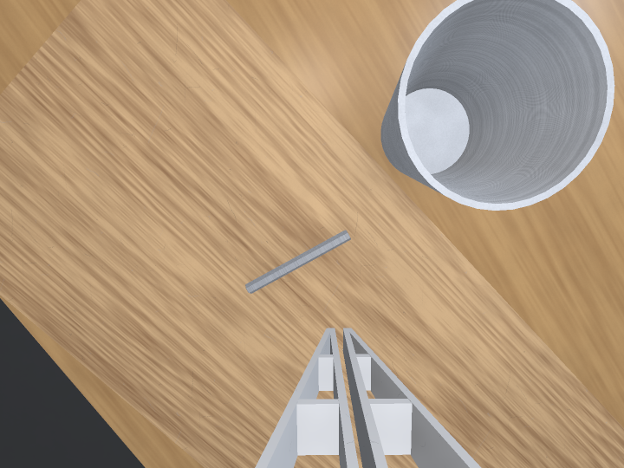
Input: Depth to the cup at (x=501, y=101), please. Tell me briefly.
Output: The depth of the cup at (x=501, y=101) is 8 inches.
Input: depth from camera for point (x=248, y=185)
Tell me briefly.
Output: The depth of point (x=248, y=185) is 10 inches.
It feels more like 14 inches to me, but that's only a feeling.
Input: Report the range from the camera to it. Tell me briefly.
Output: Point (x=248, y=185) has a depth from the camera of 10 inches.
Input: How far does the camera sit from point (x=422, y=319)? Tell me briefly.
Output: Point (x=422, y=319) sits 11 inches from the camera.
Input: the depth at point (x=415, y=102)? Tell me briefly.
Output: The distance between the lens and point (x=415, y=102) is 9 inches.
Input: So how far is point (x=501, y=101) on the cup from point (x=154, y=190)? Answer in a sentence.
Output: The Euclidean distance from point (x=501, y=101) on the cup to point (x=154, y=190) measures 9 inches.
